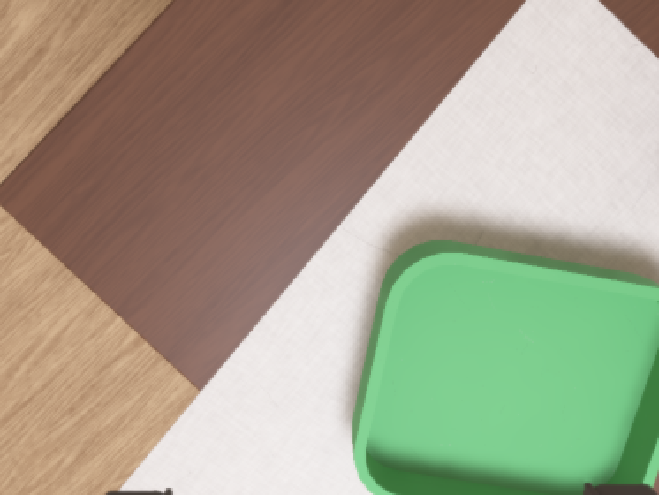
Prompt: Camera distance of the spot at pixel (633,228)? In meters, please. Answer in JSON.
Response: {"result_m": 0.445}

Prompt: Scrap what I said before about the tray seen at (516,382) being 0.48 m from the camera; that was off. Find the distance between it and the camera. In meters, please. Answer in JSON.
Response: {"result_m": 0.464}

